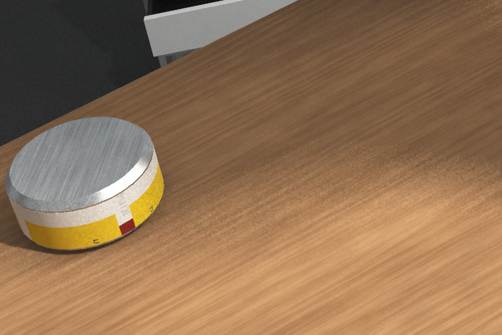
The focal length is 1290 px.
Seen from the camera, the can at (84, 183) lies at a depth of 69 centimetres.
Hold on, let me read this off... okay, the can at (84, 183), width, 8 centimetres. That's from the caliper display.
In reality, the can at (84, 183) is 8 centimetres wide.
